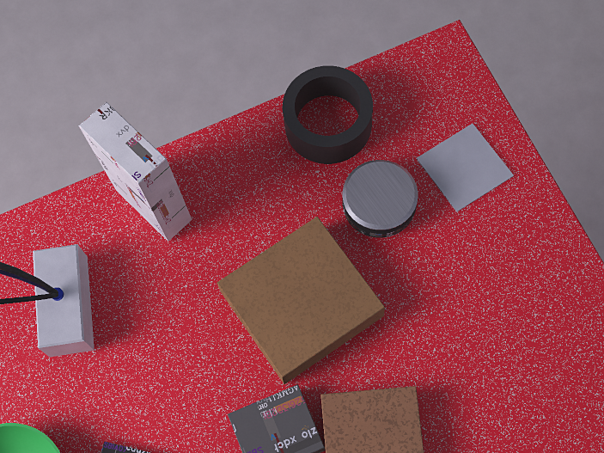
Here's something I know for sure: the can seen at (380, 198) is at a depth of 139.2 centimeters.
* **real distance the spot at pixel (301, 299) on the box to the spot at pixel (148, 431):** 27.5 centimeters
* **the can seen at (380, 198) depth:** 139.2 centimeters
